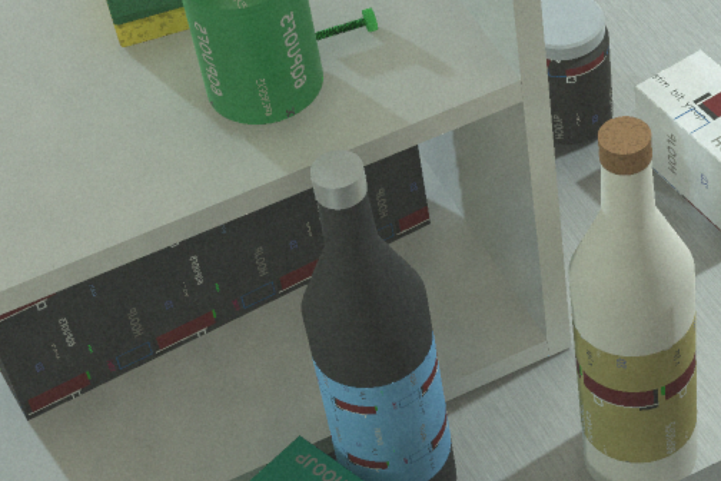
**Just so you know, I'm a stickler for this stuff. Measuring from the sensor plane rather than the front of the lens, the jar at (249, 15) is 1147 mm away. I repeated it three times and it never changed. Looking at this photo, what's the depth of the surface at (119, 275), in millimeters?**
Approx. 1364 mm

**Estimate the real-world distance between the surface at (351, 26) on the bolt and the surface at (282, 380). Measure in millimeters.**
Approx. 278 mm

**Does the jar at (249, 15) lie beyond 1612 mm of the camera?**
No

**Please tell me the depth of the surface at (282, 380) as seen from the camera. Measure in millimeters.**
Approx. 1406 mm

